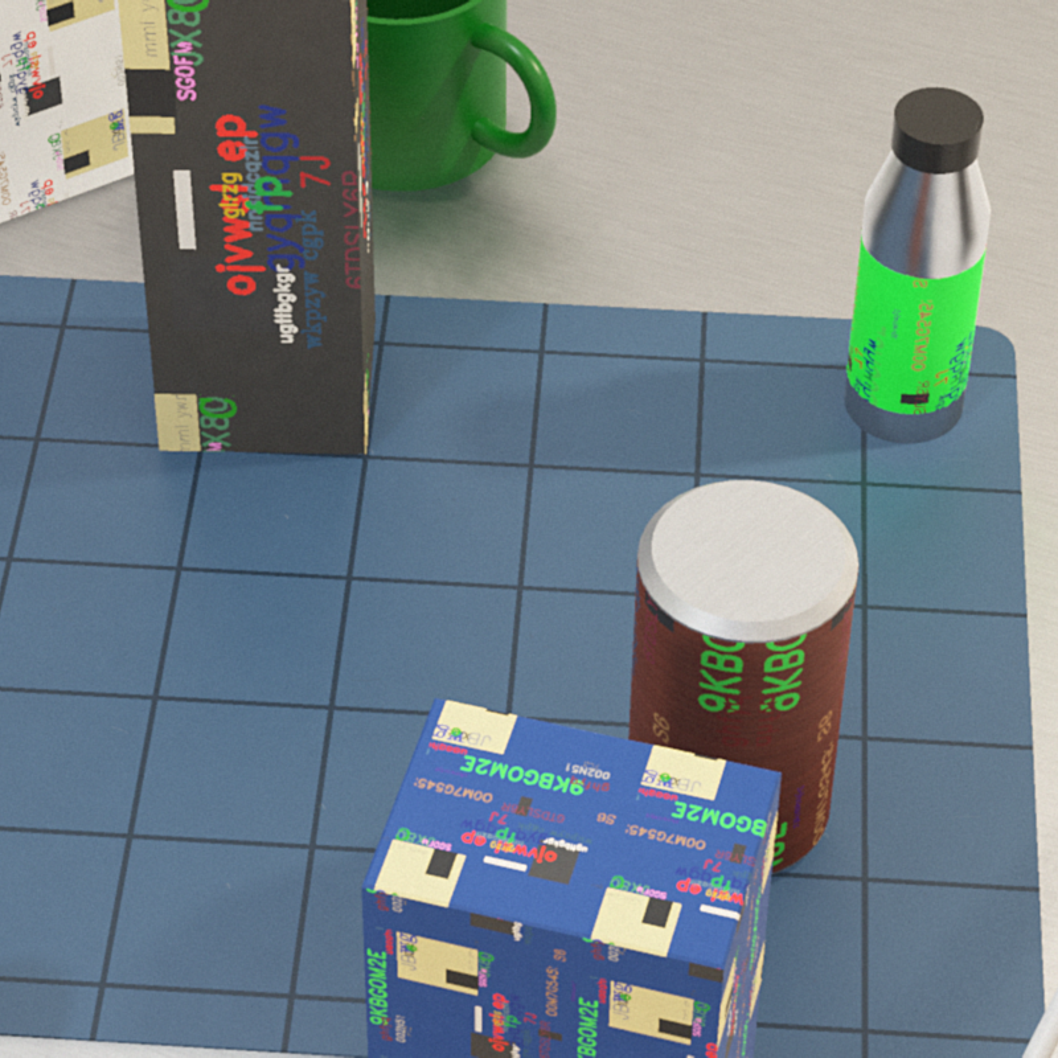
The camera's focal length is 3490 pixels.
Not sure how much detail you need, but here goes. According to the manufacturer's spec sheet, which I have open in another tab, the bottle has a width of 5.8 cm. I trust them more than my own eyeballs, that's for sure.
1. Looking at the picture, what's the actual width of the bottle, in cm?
5.8 cm
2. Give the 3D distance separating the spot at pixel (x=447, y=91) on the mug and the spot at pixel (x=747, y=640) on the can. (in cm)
50 cm
